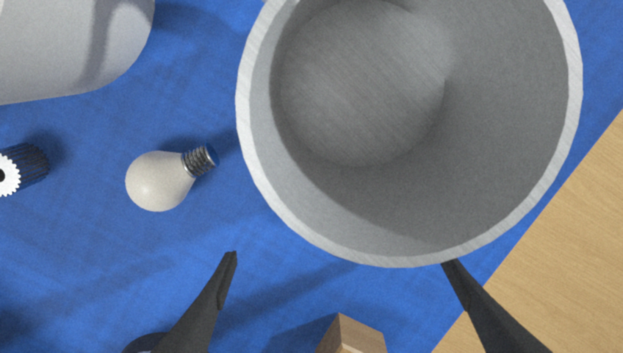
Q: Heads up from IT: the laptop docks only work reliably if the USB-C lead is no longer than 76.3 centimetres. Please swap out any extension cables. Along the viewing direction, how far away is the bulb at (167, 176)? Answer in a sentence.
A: The z-distance from the camera to the bulb at (167, 176) is 17 centimetres.
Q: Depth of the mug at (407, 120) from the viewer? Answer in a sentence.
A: The depth of the mug at (407, 120) is 18.2 centimetres.
